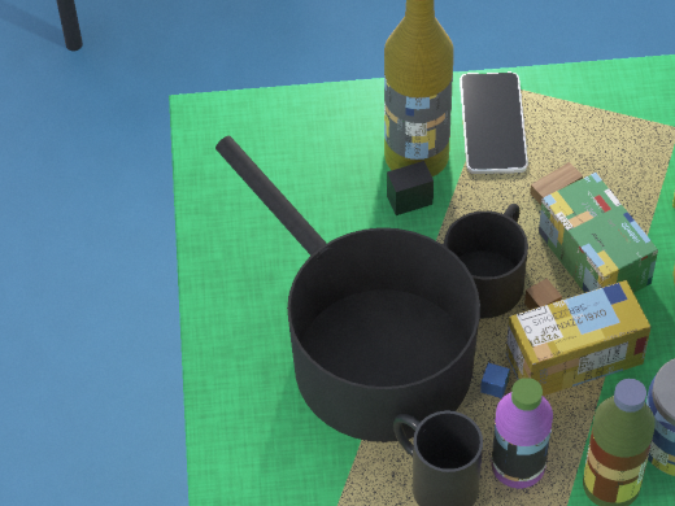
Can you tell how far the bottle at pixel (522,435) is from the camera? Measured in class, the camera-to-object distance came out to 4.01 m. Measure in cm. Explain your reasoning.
Depth ~ 401.0 cm (as stated)
So the depth is 401.0 cm.
